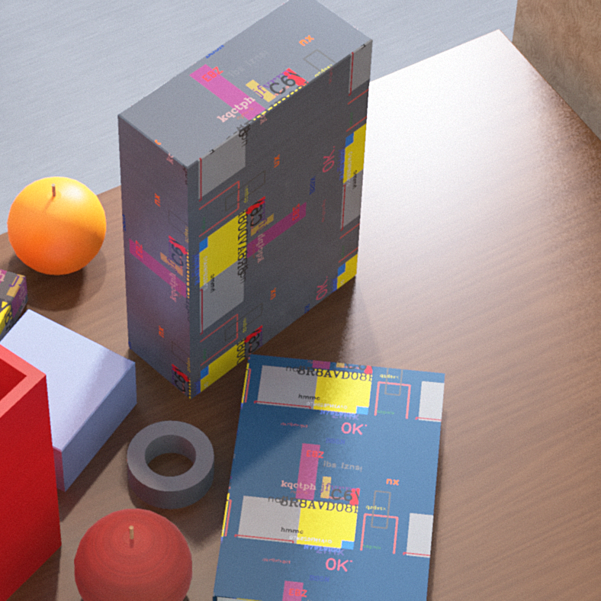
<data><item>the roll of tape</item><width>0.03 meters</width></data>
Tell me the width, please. 0.03 meters
